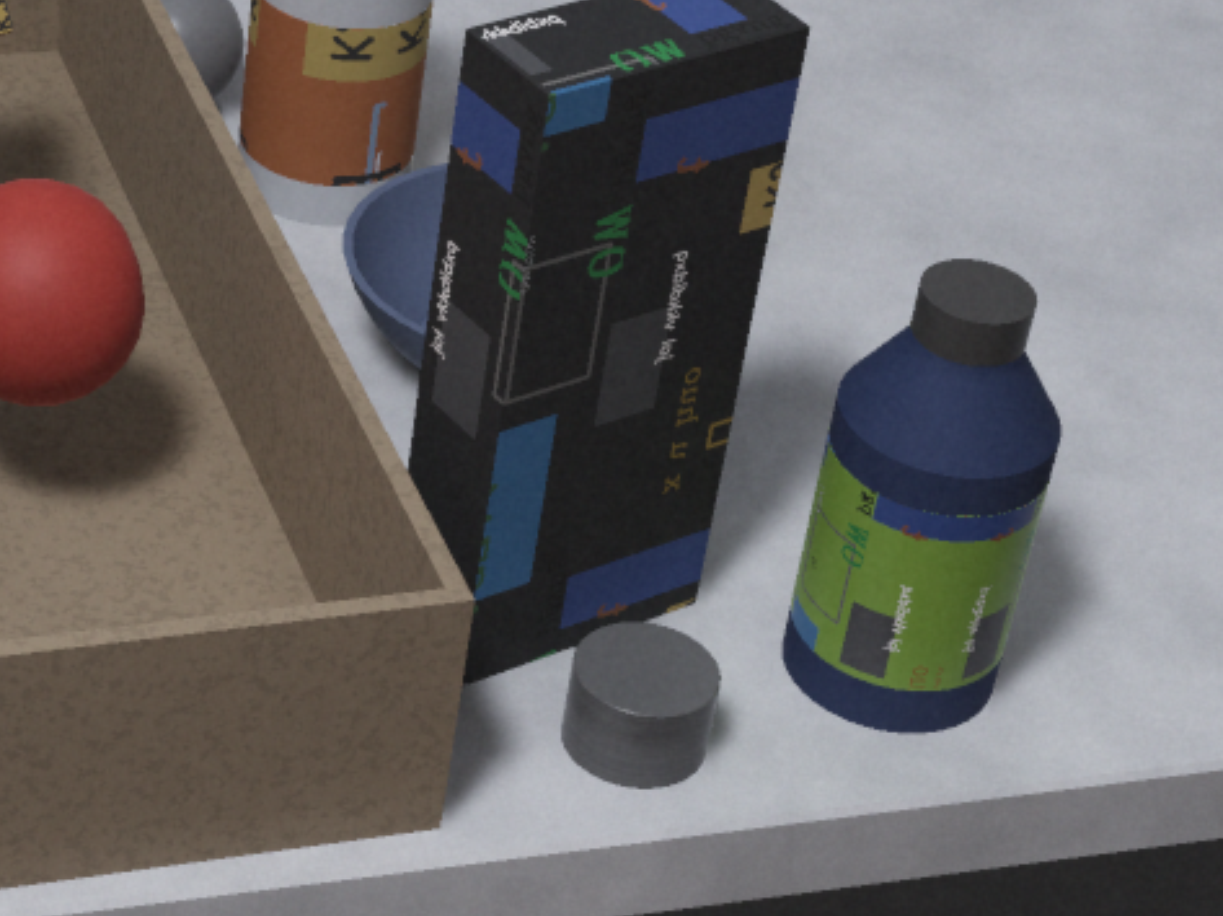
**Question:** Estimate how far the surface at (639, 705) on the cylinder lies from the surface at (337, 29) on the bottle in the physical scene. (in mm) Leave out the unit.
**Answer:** 275

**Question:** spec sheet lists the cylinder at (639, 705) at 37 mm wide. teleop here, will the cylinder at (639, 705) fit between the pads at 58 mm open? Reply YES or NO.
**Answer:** YES

